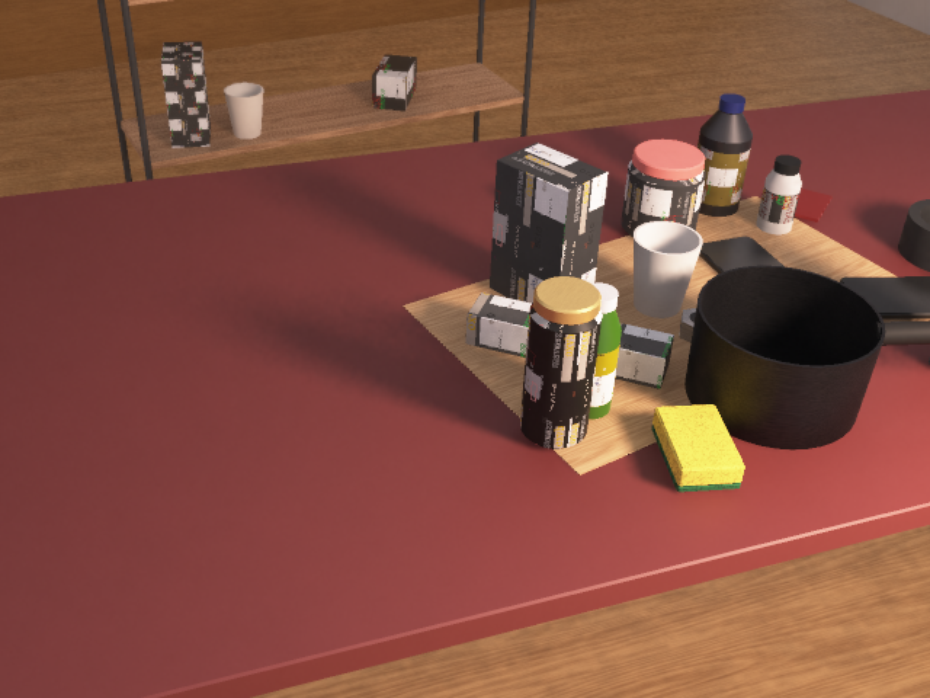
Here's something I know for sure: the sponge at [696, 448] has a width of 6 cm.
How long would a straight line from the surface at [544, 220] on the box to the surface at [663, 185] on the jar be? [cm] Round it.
Around 20 cm

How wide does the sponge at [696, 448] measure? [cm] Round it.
6 cm

